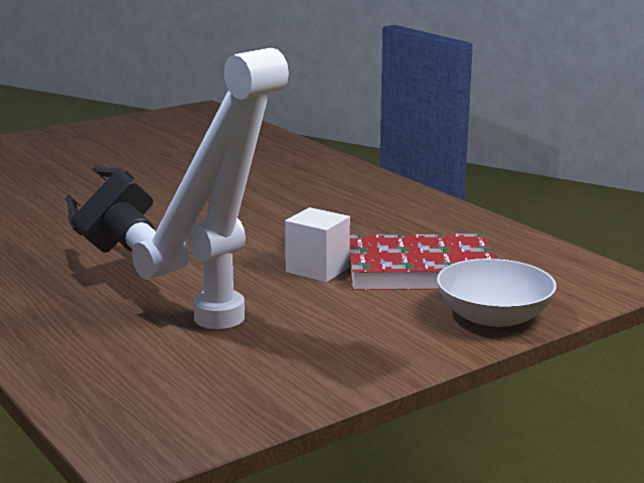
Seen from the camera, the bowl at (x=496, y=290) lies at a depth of 1.57 m.
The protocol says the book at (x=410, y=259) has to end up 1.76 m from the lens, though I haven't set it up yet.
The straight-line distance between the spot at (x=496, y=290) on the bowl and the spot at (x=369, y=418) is 0.37 m.
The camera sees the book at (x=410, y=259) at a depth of 1.64 m.
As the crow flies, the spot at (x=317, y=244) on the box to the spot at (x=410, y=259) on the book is 0.14 m.
